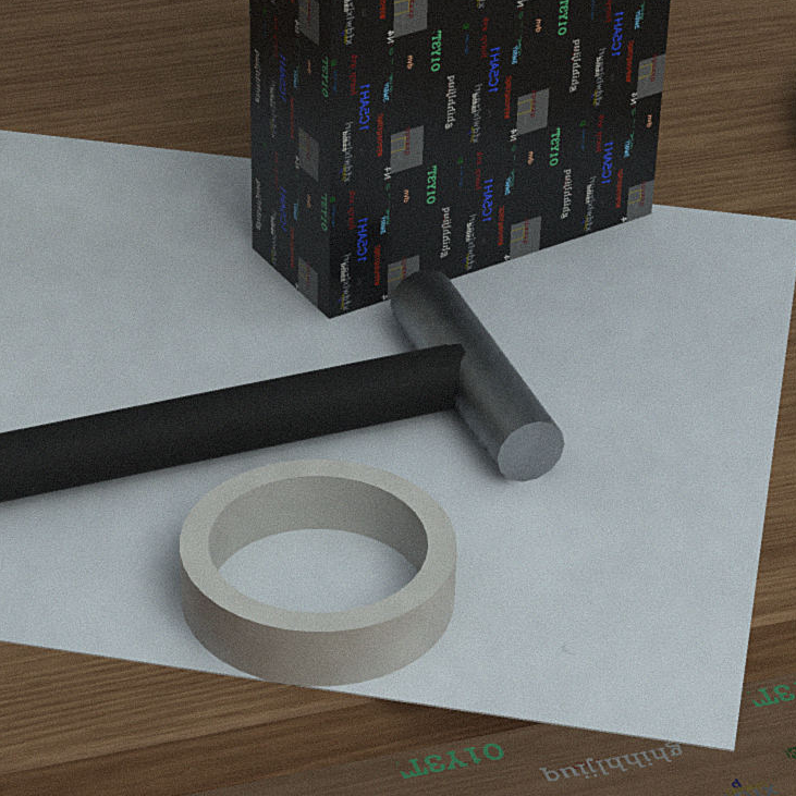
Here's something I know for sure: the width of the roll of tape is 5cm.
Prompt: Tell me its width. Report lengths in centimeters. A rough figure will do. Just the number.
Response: 5

